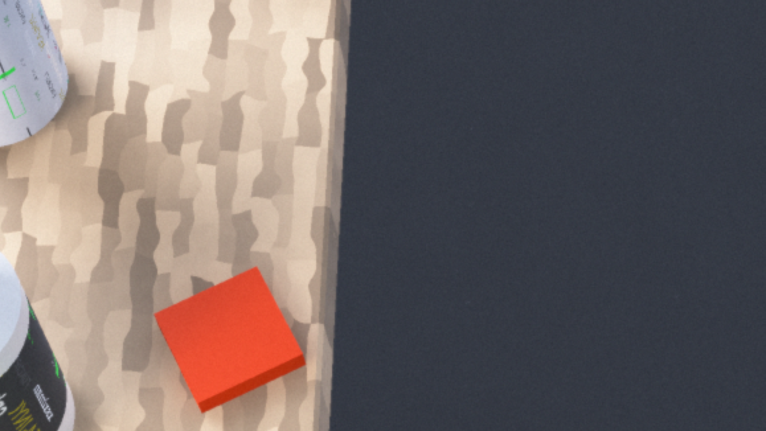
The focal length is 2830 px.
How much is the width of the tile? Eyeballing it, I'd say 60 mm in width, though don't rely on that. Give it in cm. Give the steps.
Distance from the camera ≈ 114.1 cm
Opposite edges: (178, 363), (282, 314)
Apparent span = √((282 - 178)² + (363 - 314)²) = 115 px
Actual span = distance from the camera · apparent span / focal length = 114.1 · 115 / 2830 = 4.6 cm
